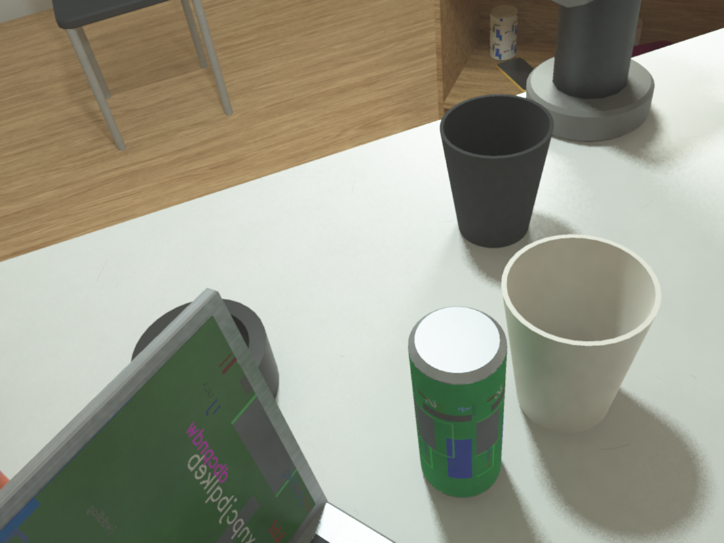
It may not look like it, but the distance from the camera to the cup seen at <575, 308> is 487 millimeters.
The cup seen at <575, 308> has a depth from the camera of 487 millimeters.
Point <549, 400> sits 452 millimeters from the camera.
